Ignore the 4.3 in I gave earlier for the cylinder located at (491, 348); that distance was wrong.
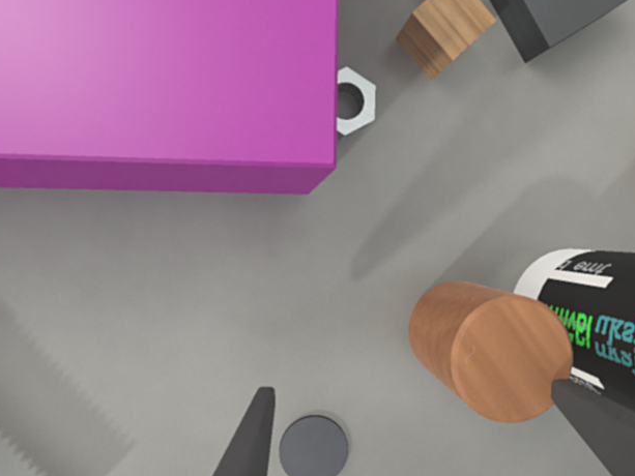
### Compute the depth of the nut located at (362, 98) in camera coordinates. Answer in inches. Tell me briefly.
I'd say 6.1 in.

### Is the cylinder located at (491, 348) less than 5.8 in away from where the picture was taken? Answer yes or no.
yes

